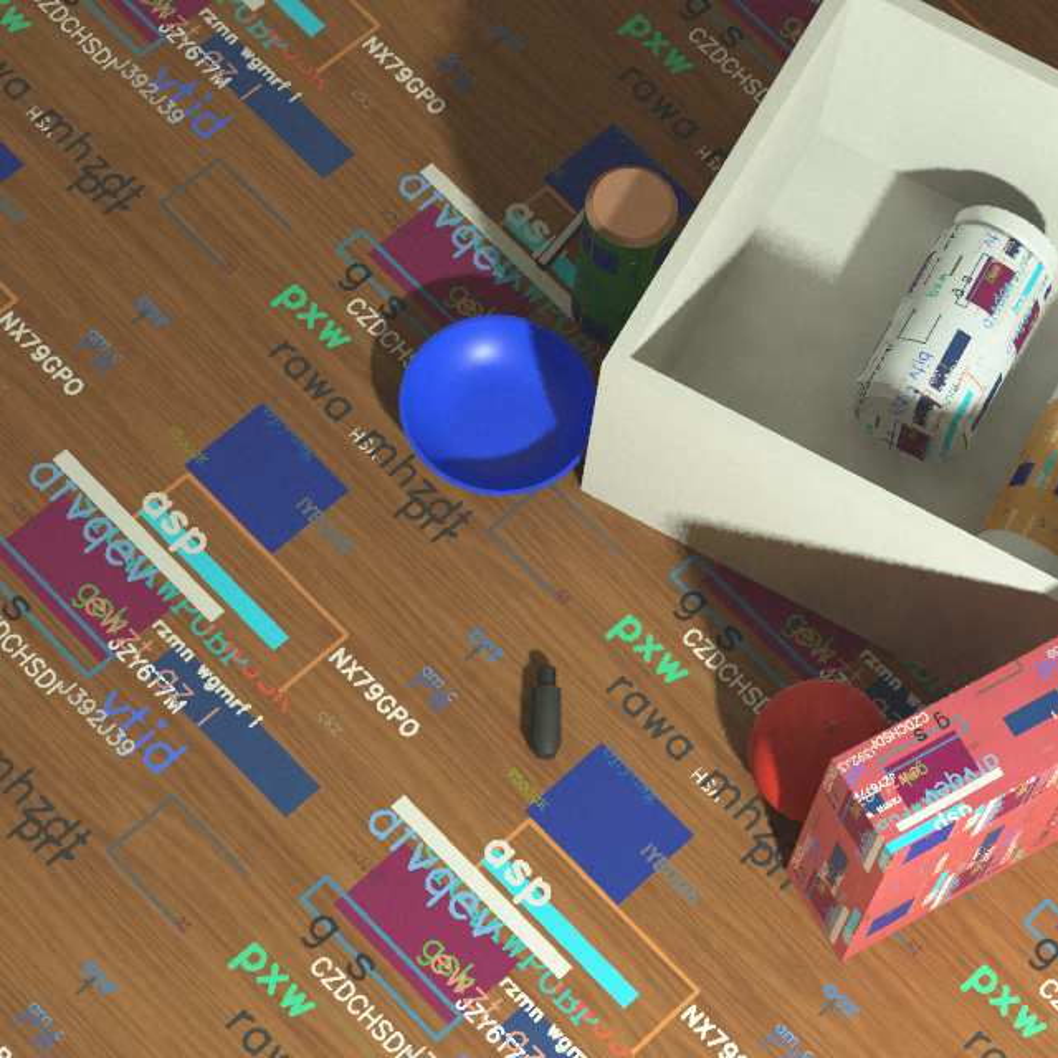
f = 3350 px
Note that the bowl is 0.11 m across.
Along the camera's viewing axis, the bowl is 1.93 m out.
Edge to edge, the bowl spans 0.11 m.
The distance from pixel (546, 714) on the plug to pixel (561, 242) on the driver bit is 0.3 m.
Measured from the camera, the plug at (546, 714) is 1.85 m away.
